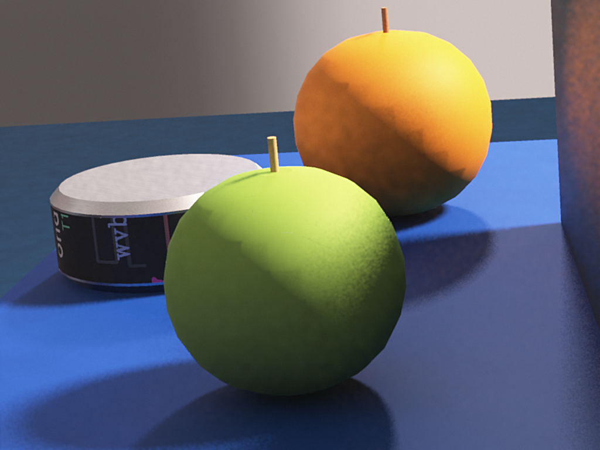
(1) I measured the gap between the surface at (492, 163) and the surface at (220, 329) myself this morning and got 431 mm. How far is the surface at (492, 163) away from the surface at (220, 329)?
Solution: 431 mm
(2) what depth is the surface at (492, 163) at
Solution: approx. 995 mm
